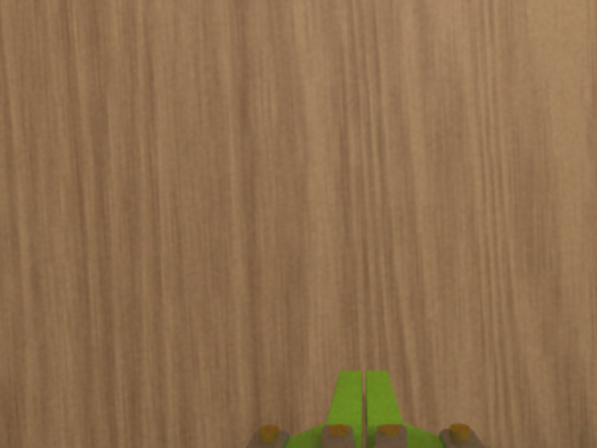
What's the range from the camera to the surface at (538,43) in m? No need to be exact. 0.2
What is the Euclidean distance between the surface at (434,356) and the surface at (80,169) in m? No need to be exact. 0.16
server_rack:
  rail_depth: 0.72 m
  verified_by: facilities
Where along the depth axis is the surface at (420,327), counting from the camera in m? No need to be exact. 0.21
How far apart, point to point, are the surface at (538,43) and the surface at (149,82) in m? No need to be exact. 0.15
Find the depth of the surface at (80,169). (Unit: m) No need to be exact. 0.22
